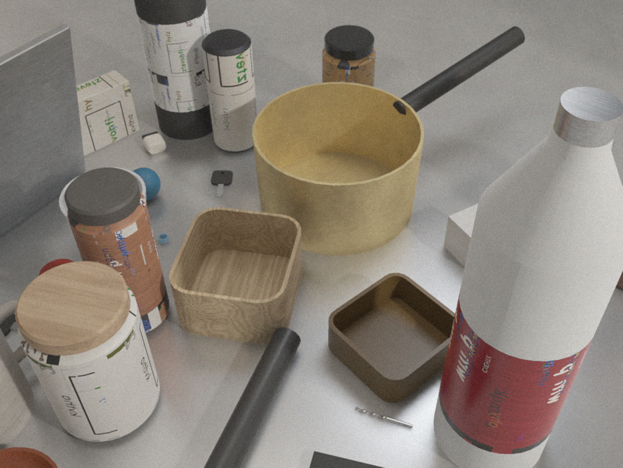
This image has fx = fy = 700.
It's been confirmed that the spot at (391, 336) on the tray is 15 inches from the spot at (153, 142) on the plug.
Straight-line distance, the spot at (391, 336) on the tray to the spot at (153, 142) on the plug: 15 inches.
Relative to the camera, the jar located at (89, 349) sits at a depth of 19.4 inches.
